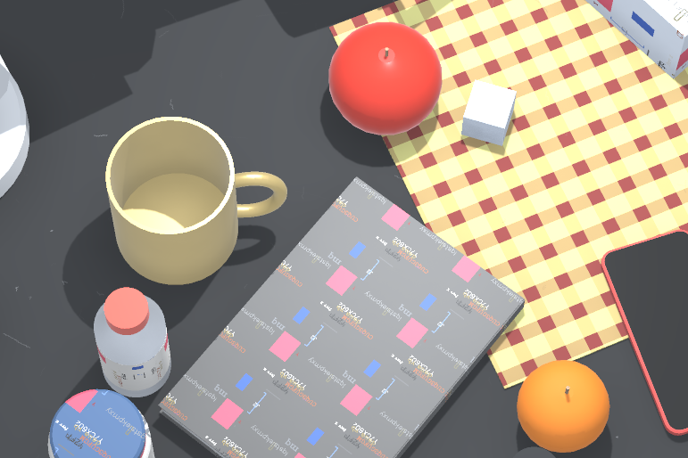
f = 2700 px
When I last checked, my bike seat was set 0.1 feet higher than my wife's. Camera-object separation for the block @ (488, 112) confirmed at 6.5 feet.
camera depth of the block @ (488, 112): 6.5 feet.
